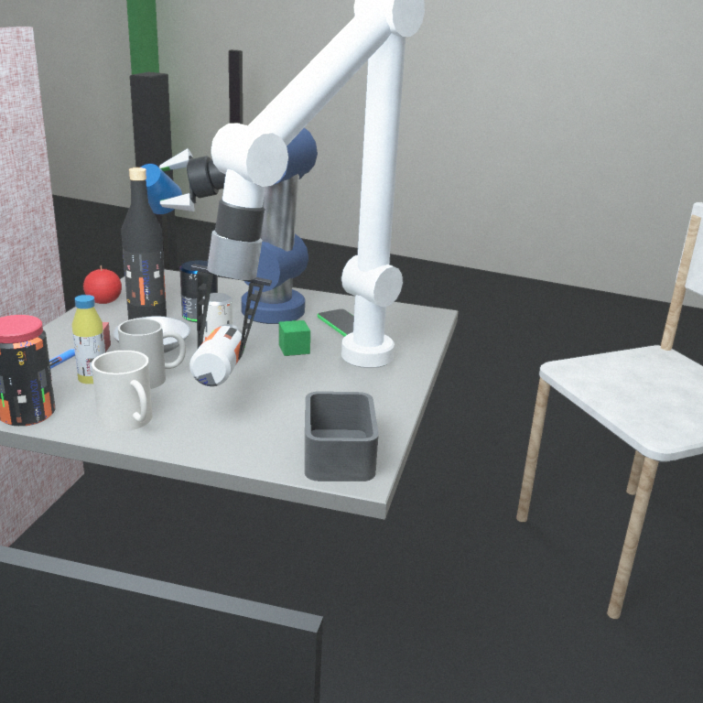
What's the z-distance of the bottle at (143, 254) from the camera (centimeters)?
~150 centimetres
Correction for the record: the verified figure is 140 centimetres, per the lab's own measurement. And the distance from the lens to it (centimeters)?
140 centimetres
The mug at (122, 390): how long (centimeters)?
~12 centimetres
